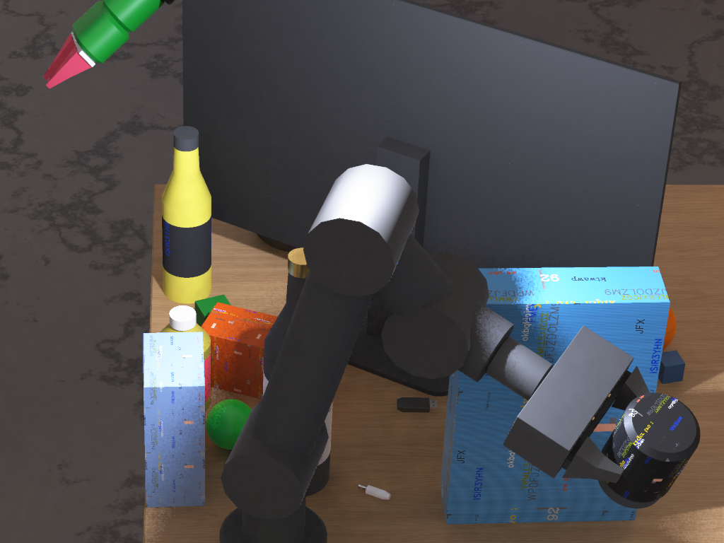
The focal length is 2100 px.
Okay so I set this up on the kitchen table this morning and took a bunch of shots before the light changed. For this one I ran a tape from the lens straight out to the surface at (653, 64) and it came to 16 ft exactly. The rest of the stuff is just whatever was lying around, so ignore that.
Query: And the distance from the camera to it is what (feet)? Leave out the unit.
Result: 16
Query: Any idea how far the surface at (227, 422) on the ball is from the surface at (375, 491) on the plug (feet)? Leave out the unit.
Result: 0.6
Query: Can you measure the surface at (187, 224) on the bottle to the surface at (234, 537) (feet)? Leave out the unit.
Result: 1.5
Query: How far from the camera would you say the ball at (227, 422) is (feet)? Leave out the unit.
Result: 7.5
